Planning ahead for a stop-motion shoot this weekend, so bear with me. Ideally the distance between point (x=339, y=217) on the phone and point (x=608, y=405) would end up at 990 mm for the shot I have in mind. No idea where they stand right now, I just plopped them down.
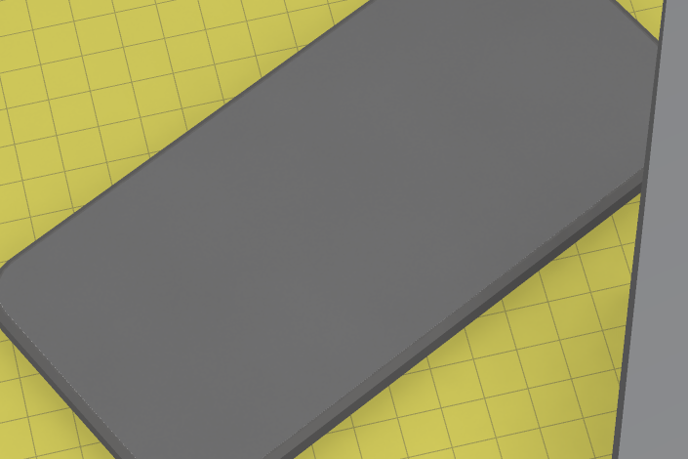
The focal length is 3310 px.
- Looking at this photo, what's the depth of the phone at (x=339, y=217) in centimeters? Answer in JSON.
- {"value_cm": 74.1}
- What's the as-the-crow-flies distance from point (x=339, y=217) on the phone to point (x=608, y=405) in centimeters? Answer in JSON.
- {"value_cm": 7.3}
